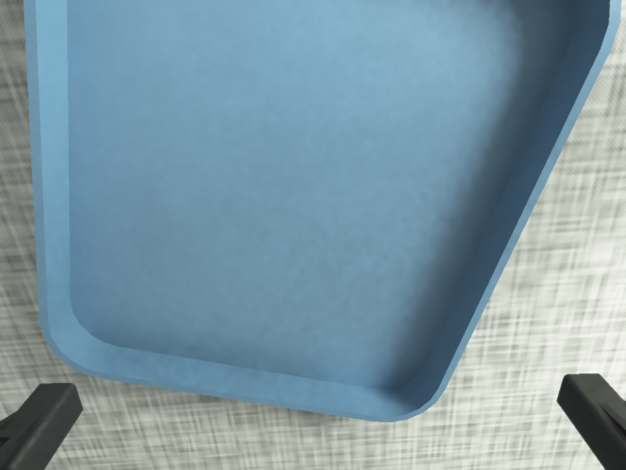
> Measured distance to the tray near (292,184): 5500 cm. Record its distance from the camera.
About 22.8 cm, going by the photo. Is 5500 cm a typo?
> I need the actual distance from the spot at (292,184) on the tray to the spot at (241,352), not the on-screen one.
~12.3 cm
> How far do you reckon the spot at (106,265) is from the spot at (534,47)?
~26.3 cm
